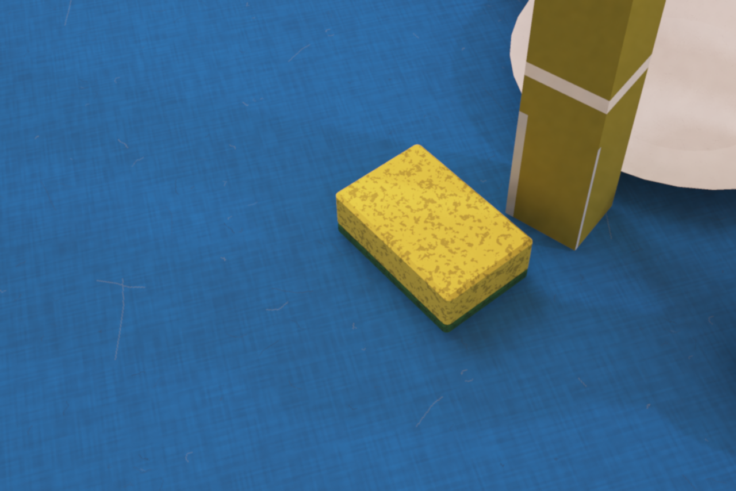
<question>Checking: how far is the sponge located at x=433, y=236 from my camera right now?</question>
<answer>19.6 inches</answer>
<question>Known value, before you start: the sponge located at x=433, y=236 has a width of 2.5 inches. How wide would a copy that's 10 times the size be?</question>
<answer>25 inches</answer>
